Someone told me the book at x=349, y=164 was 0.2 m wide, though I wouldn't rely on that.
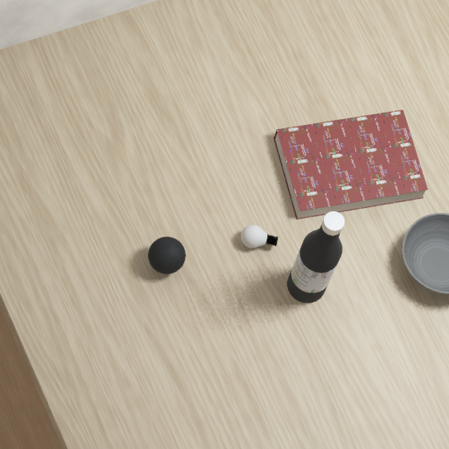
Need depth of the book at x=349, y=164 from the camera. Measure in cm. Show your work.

Real span ≈ 14.9 cm
Opposite edges: (343, 119), (358, 208)
Span in pixels = √((358 - 343)² + (208 - 119)²) = 90 px
Focal length ≈ 2050 px
Distance = focal length × real span / span in pixels = 2050 × 14.9 / 90 = 339.4 cm
